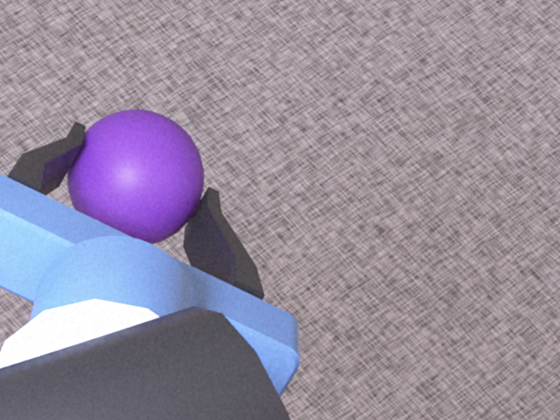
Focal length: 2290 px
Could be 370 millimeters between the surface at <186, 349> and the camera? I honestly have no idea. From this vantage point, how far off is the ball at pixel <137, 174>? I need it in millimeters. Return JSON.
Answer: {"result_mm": 917}
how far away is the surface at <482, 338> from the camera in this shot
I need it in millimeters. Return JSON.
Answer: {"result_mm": 2157}
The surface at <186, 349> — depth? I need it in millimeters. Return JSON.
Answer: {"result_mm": 694}
